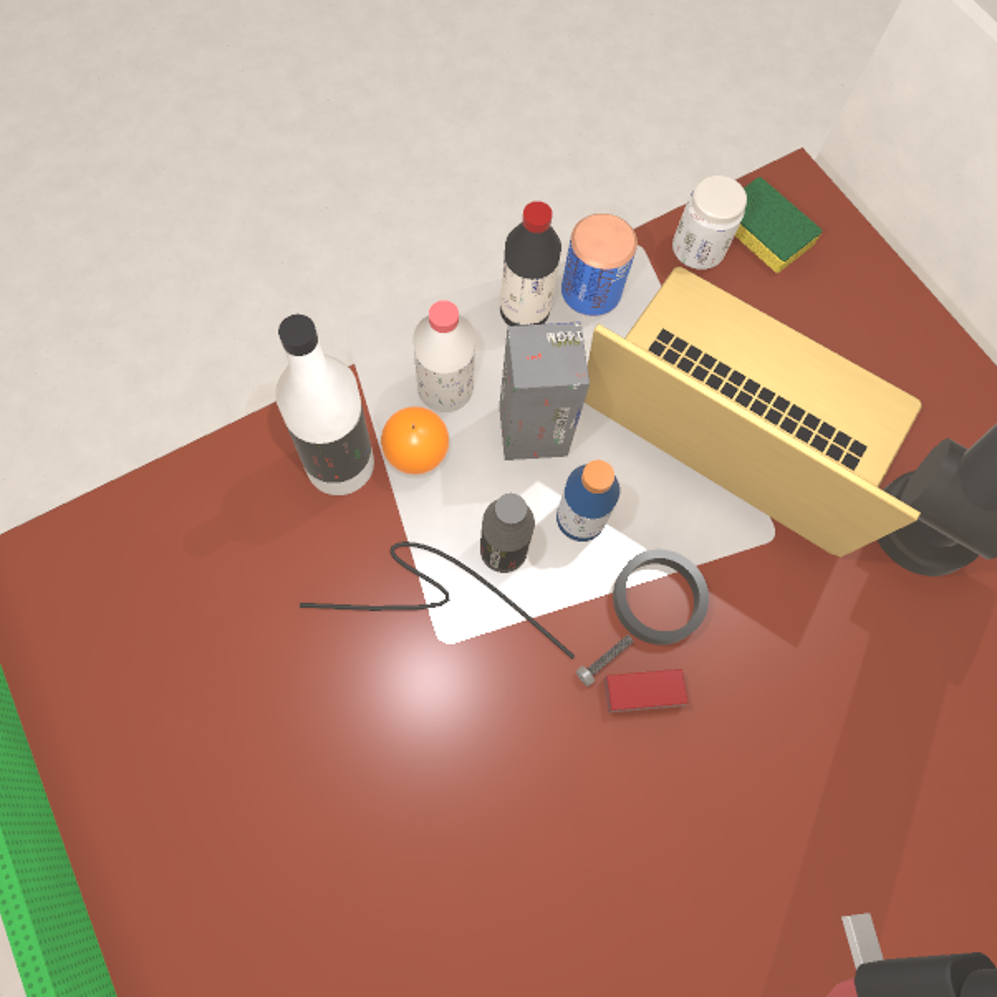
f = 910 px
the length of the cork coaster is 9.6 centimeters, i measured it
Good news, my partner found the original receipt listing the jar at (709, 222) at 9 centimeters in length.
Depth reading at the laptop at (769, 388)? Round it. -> Approx. 85 centimeters
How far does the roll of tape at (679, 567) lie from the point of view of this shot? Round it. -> Approx. 78 centimeters
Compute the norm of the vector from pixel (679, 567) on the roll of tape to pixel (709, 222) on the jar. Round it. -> Approx. 32 centimeters
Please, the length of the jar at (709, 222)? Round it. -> 9 centimeters
